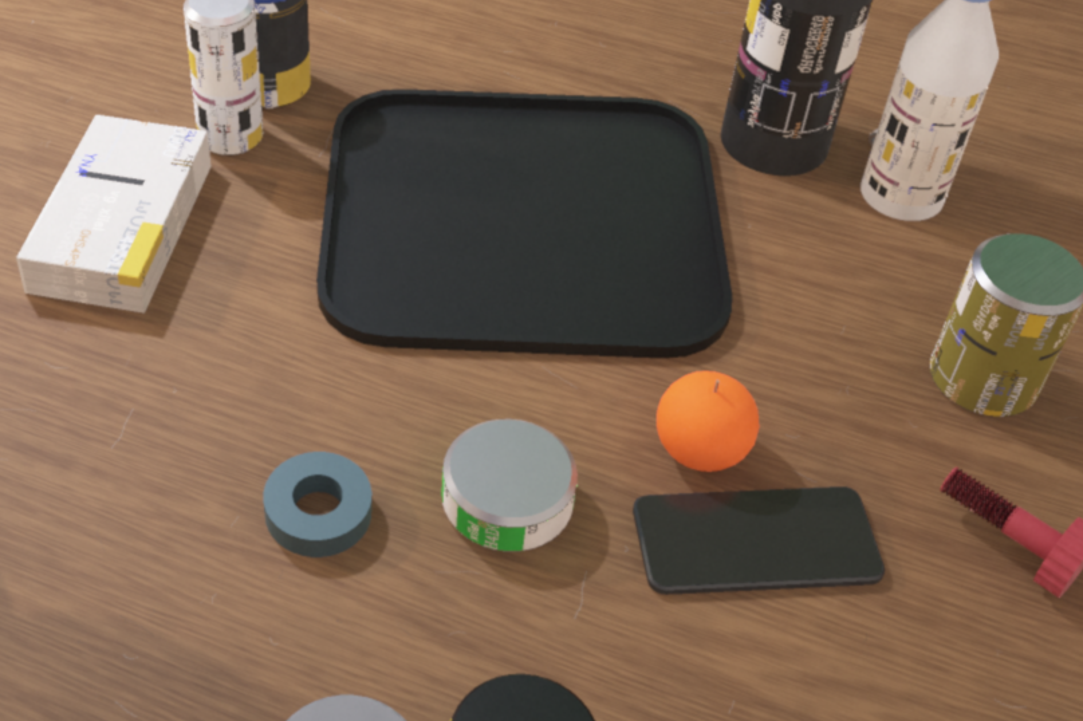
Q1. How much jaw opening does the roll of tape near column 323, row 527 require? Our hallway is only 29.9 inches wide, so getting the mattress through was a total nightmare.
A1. 2.6 inches

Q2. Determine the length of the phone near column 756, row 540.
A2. 5.8 inches

